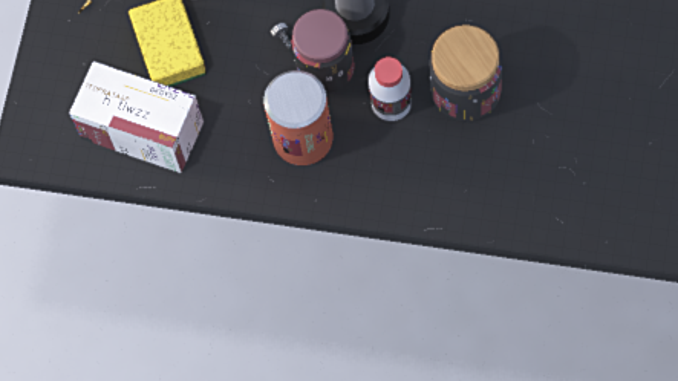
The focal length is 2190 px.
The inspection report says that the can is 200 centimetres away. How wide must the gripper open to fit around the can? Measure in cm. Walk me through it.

Depth: about 200.0 cm (given)
Edges: (269, 123), (328, 112)
Size in the image = sqrt((328 - 269)^2 + (123 - 112)^2) = 60 px
True size = depth * size in the image / focal length = 200.0 * 60 / 2190 = 5.5 cm
